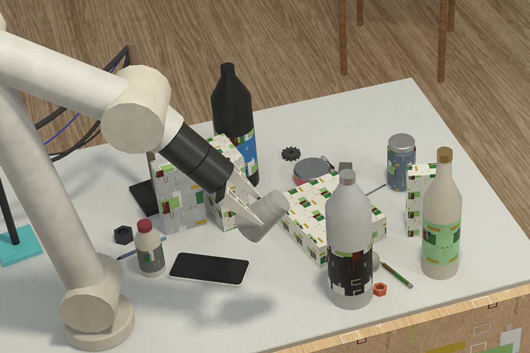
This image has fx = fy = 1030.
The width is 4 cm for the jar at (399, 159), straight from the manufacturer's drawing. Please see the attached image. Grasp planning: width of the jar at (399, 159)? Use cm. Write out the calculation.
True size = 4.0 cm (your figure)
There's nothing to calculate: the width is 4.0 cm.
